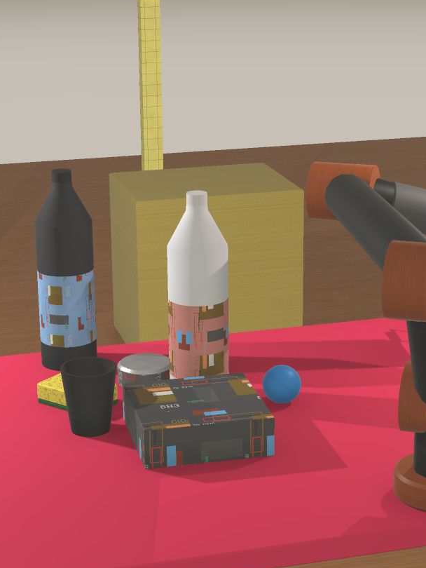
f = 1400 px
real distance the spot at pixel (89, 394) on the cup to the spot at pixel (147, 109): 2.7 m
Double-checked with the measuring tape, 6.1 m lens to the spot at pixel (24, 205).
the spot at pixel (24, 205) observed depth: 6.1 m
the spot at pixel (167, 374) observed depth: 2.2 m
